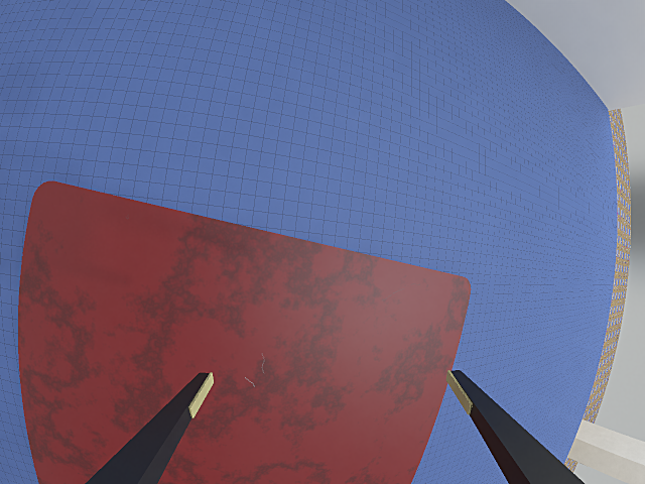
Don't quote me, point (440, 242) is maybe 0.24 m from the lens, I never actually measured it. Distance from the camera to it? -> That's 0.266 m.
